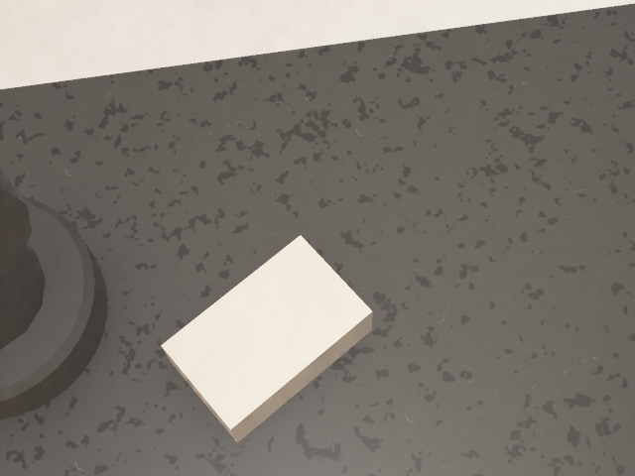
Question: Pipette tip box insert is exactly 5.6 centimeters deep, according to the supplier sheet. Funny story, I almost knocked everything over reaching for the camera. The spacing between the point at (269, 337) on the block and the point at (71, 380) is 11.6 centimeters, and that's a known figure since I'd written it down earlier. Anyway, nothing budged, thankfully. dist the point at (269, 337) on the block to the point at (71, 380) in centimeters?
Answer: 11.6 cm

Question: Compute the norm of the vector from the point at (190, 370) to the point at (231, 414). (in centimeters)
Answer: 3.3 cm

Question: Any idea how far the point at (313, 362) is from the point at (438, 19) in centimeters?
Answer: 109.8 cm

